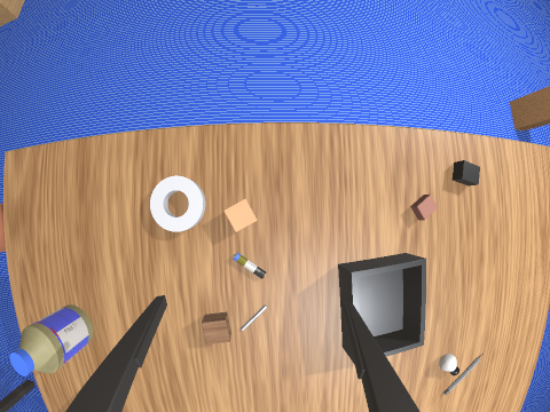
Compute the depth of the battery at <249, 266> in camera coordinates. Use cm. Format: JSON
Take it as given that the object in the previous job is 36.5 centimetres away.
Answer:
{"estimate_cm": 33.9}
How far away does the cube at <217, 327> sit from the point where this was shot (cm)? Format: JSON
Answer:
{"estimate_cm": 31.6}
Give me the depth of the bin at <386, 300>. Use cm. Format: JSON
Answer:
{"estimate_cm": 36.1}
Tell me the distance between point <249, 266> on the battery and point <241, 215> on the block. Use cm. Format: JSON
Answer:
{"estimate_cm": 6.4}
